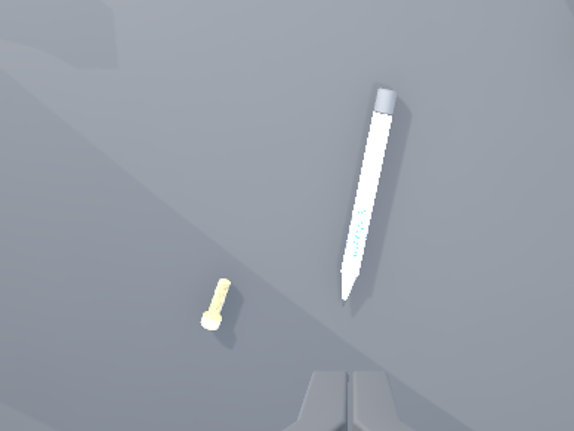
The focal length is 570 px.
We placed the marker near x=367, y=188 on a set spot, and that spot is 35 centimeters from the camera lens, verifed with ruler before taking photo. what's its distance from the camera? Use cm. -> 35 centimeters.
